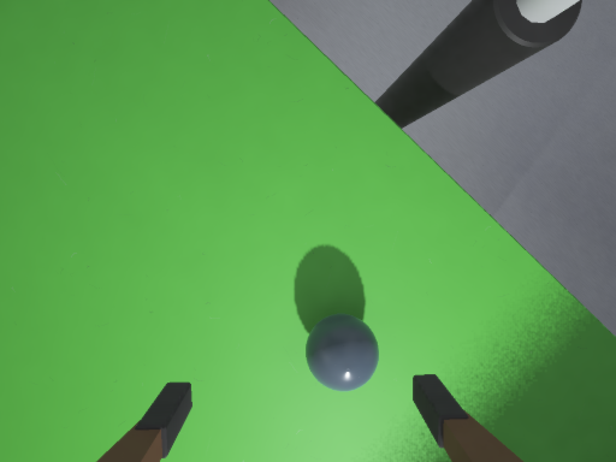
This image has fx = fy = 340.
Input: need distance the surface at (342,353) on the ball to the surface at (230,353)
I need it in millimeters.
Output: 136 mm
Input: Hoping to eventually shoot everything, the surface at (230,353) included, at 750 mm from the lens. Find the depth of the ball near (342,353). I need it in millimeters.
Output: 303 mm
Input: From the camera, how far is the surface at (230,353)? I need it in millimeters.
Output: 369 mm
